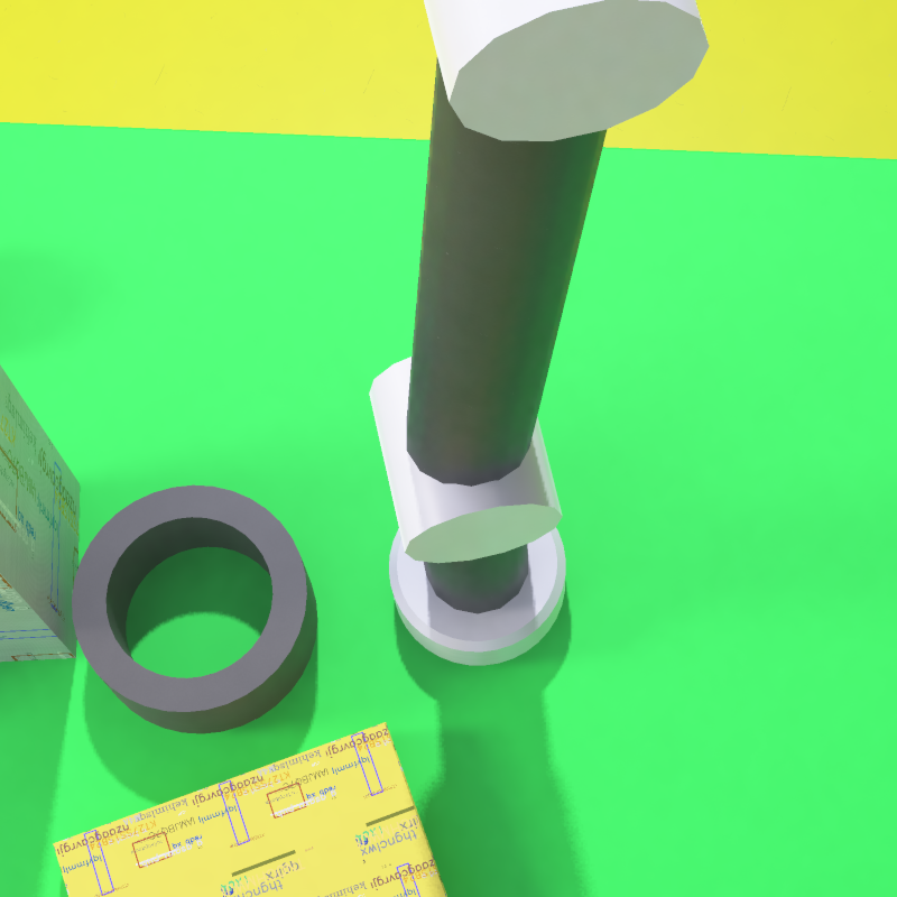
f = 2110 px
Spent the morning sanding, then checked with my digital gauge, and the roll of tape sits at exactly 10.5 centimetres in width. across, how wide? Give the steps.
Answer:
Real size: about 10.5 cm, as given
Answer: 10.5 cm
